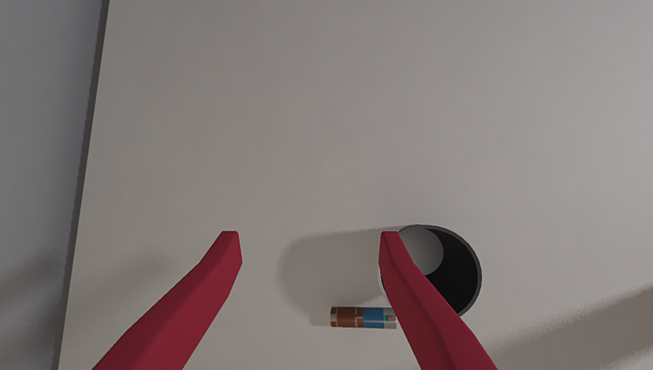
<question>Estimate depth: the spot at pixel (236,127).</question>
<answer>It's roughly 13.9 inches from the lens.</answer>
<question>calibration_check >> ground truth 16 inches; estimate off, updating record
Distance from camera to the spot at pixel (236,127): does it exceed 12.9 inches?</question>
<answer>Yes</answer>
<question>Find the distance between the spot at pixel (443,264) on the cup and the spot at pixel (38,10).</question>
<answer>24.6 inches</answer>
